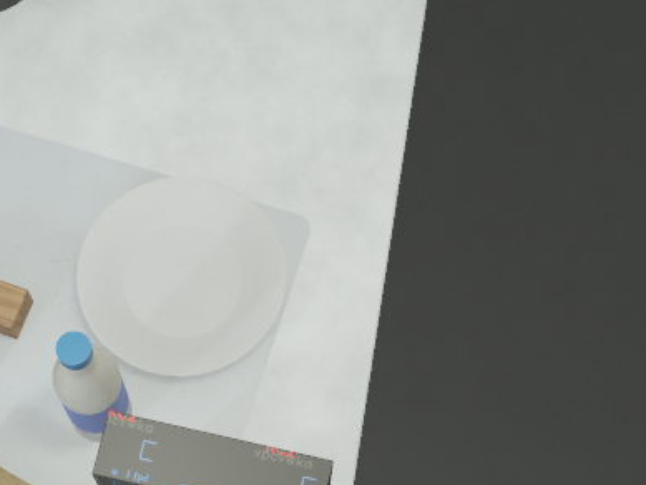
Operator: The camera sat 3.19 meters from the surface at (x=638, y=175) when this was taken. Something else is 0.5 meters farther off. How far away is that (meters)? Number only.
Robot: 3.69
